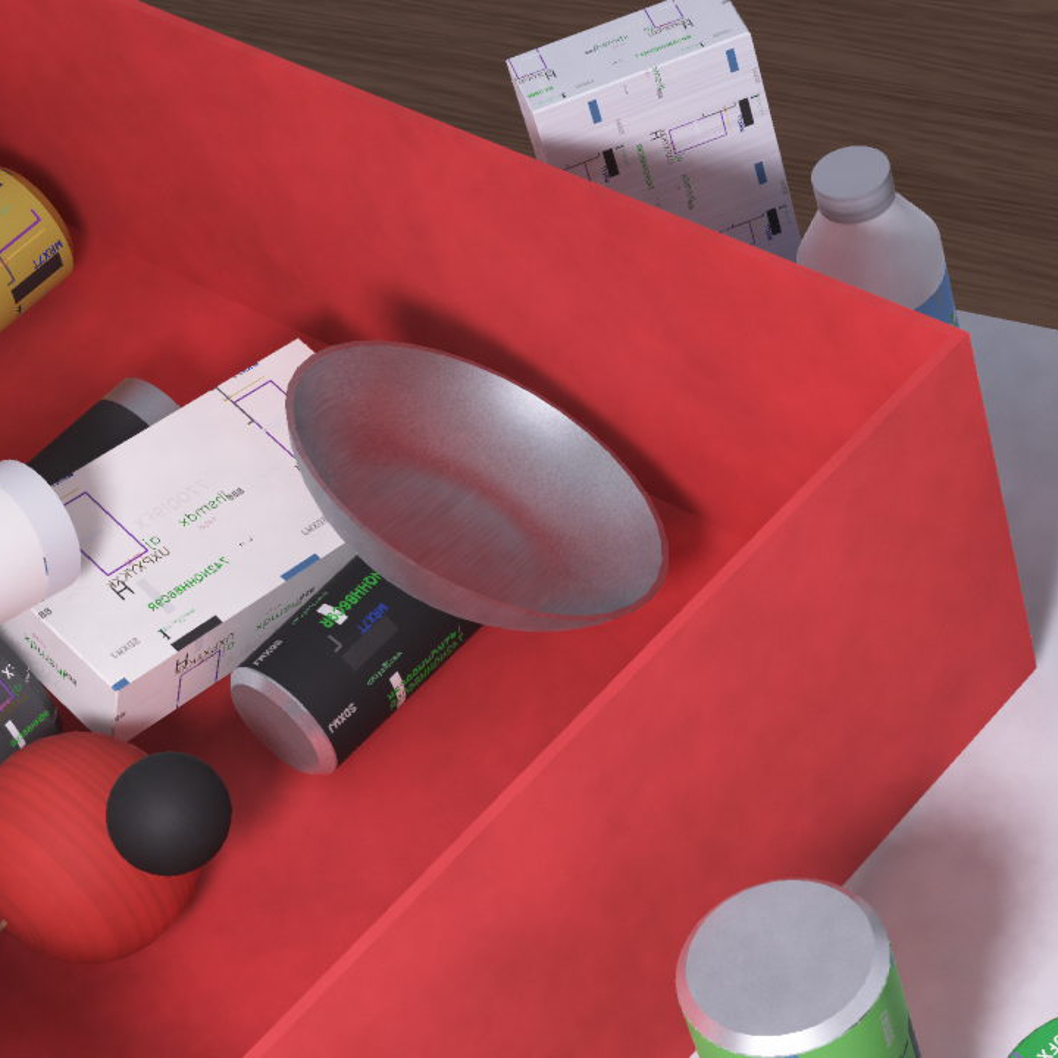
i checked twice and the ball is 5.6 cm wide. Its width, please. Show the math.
Physical span ≈ 5.6 cm (as stated)
Answer: 5.6 cm
